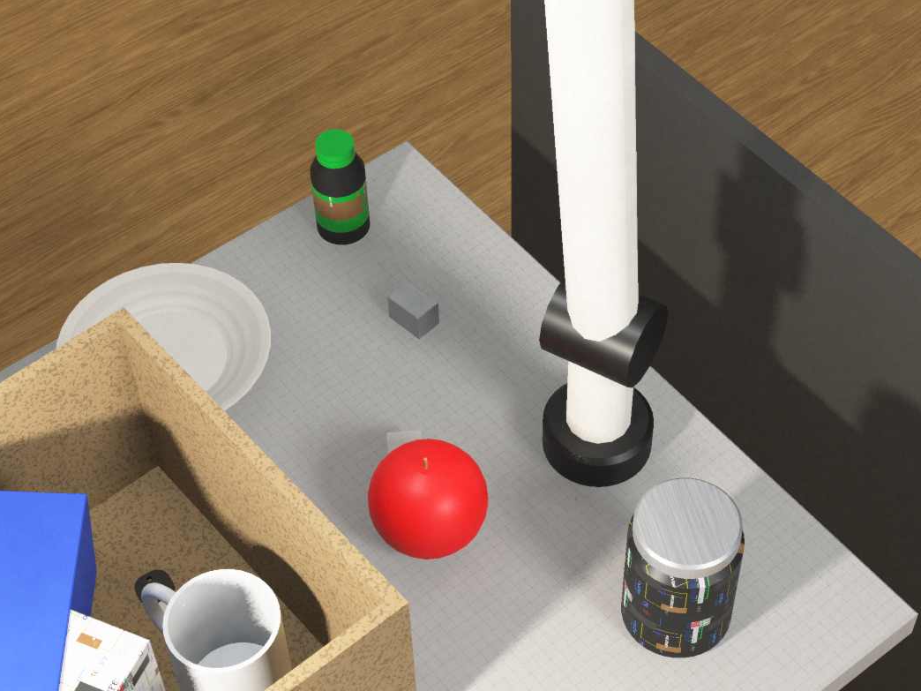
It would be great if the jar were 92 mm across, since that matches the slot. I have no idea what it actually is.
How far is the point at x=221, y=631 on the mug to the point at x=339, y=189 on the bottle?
My estimate is 375 mm.
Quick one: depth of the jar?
Its depth is about 1151 mm.
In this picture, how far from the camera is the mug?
1230 mm from the camera.
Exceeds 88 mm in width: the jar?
No
